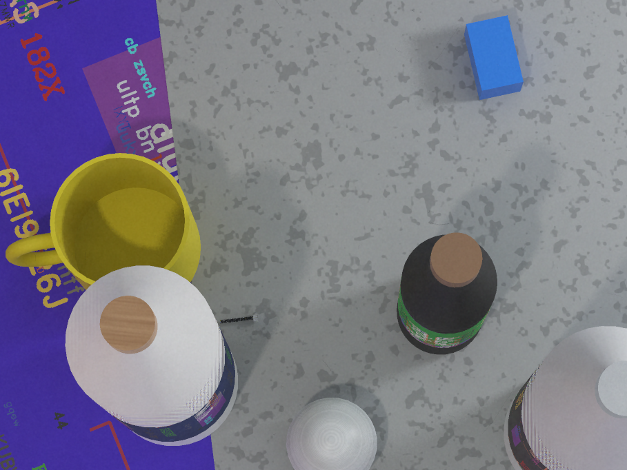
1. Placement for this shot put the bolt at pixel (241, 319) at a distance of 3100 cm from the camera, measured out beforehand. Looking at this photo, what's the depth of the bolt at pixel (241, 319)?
That 3100 cm doesn't fit this picture. I'd estimate 147.4 cm.
